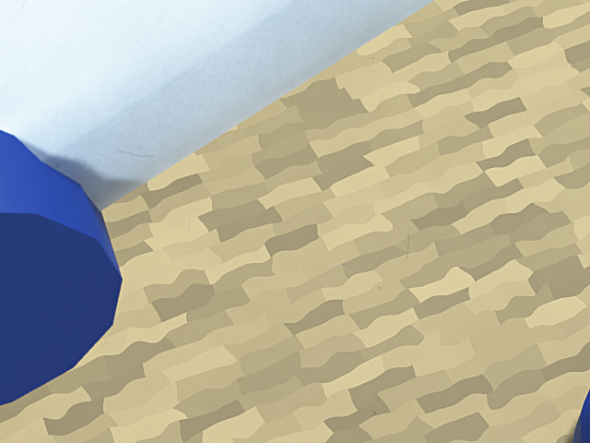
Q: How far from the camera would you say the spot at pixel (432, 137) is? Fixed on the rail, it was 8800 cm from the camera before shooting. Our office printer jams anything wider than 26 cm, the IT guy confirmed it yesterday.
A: That 8800 cm doesn't fit this picture. I'd estimate 81 cm.
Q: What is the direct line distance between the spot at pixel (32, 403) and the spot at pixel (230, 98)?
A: Around 44.5 cm.
